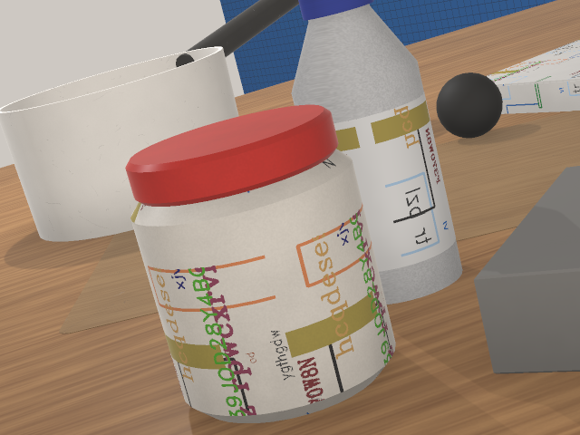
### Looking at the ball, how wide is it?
I'd put it at 4.1 centimetres.

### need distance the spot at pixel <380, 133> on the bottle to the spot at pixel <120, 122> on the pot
Estimated: 30.9 centimetres.

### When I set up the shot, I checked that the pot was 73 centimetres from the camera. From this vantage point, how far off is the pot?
73 centimetres from the camera.

